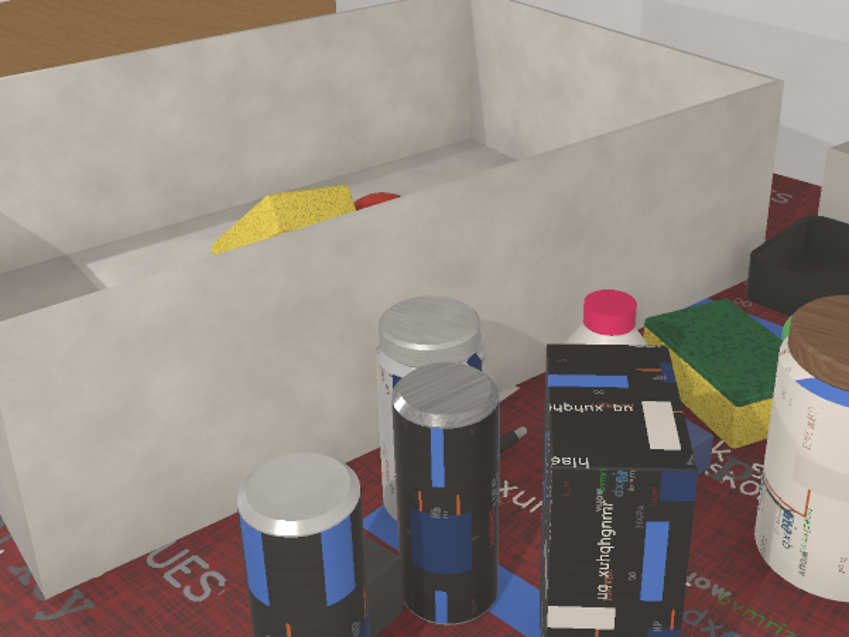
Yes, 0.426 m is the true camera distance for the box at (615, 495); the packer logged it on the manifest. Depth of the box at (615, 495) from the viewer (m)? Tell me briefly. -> 0.426 m, going by the figure you gave.
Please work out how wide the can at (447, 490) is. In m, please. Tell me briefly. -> 0.051 m wide.
